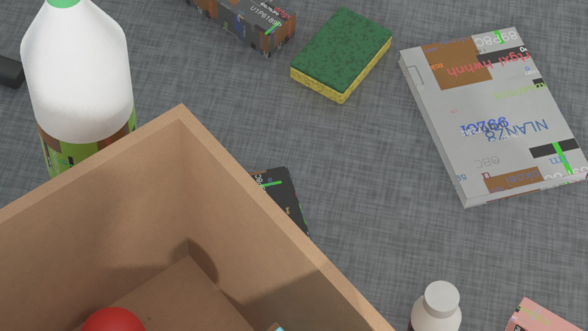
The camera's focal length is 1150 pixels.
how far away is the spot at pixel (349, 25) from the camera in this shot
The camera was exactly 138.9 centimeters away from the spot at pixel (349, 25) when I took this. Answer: 138.9 centimeters
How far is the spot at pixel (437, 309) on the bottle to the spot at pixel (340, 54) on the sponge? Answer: about 40.3 centimeters
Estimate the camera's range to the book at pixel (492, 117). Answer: about 132.5 centimeters
